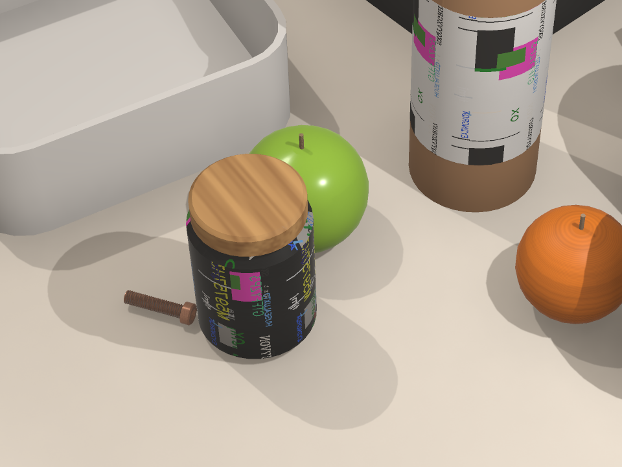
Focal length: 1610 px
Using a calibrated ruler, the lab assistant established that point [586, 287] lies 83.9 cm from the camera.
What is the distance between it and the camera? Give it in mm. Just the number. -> 839
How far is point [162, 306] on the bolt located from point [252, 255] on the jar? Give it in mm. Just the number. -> 101
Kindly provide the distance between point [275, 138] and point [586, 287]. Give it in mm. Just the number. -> 189
